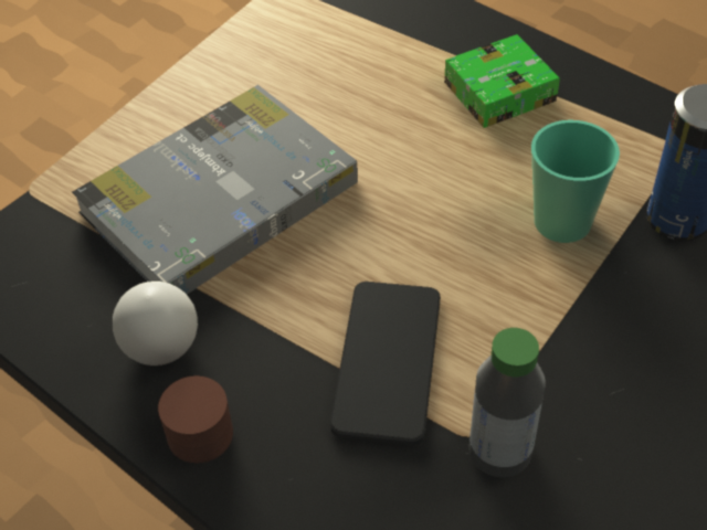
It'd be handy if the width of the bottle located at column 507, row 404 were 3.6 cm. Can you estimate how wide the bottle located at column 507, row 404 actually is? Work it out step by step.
Depth ≈ 72.4 cm
Edges: (474, 397), (541, 407)
Size in pixels = √((541 - 474)² + (407 - 397)²) = 68 px
Focal length ≈ 1090 px
True size = depth · size in pixels / focal length = 72.4 · 68 / 1090 = 4.5 cm
